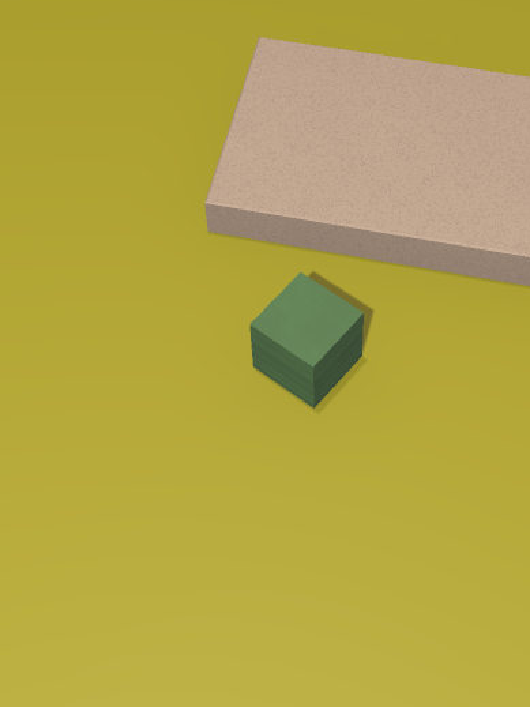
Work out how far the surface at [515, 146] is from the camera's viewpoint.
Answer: 24.9 inches.
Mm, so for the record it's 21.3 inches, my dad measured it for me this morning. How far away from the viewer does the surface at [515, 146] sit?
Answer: 21.3 inches.
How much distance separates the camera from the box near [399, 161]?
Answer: 21.2 inches.
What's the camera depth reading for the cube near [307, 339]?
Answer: 19.3 inches.
